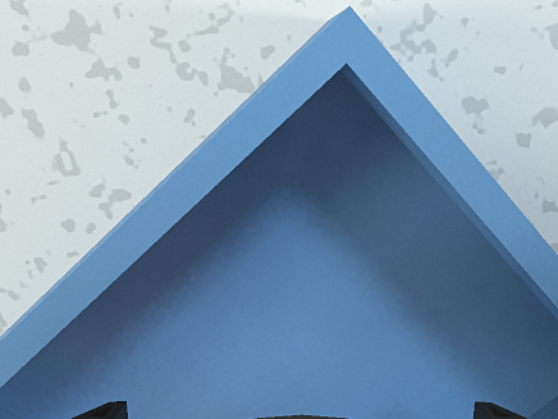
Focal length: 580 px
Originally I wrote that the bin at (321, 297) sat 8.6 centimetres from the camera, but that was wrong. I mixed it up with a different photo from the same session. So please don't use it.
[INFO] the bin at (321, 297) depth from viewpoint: 21.3 centimetres
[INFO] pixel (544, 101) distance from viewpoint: 19.4 centimetres
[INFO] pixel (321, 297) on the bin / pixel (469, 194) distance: 9.9 centimetres
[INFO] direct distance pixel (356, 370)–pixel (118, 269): 12.1 centimetres
